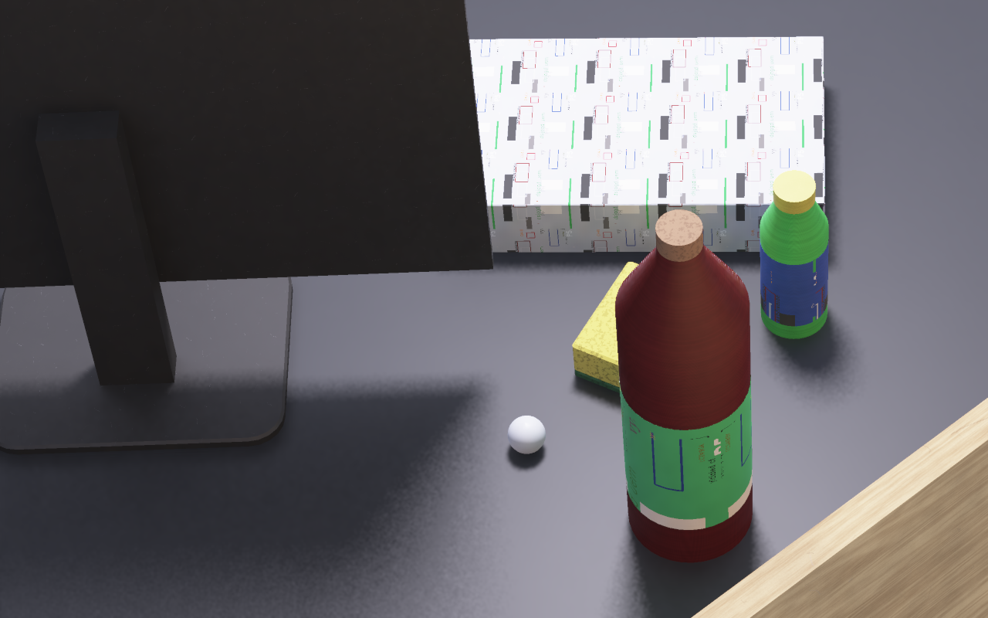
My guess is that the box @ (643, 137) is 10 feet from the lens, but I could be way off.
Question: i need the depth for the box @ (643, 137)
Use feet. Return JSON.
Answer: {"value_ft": 8.2}

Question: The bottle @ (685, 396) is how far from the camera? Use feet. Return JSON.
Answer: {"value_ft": 7.1}

